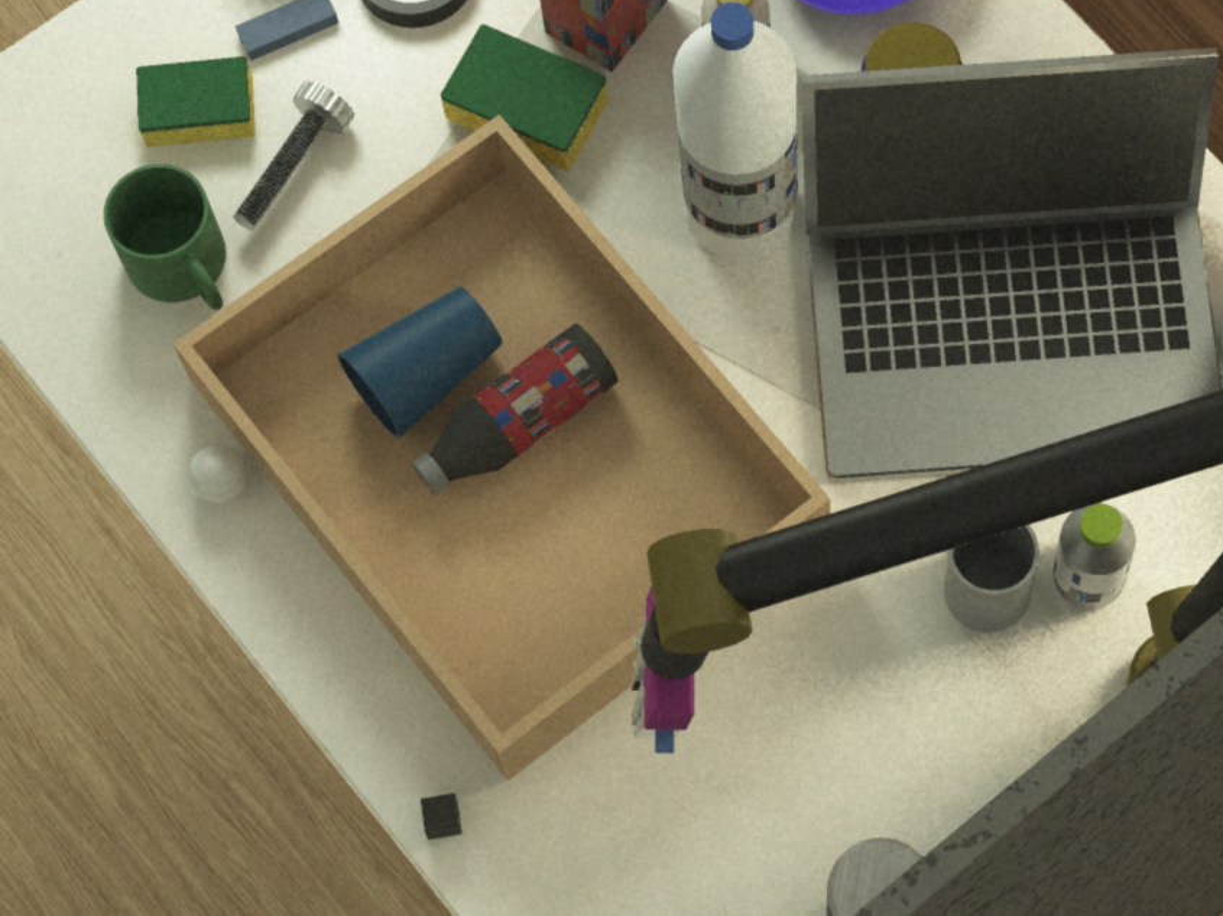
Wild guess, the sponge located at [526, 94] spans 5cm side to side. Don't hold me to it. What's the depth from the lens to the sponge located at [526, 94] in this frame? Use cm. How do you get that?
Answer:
Actual size ≈ 7.0 cm
Edges: (511, 127), (544, 49)
Size in pixels = √((544 − 511)² + (127 − 49)²) = 85 px
Focal length ≈ 3320 px
Depth = focal length × actual size / size in pixels = 3320 × 7.0 / 85 = 273.4 cm
